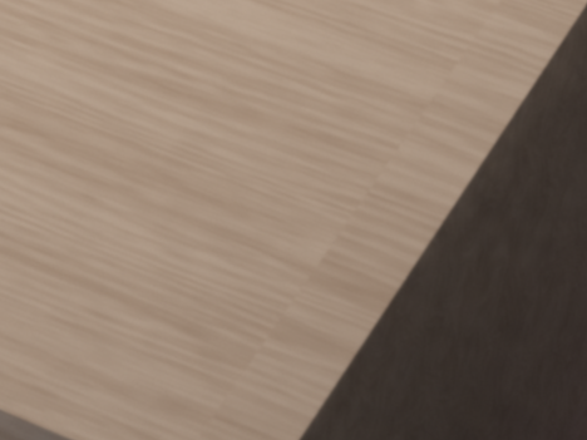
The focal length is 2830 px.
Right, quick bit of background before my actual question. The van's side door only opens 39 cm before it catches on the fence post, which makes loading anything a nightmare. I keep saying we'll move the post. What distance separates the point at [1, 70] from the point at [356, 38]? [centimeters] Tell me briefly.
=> The 3D distance between the point at [1, 70] and the point at [356, 38] comes to 7.3 centimetres.
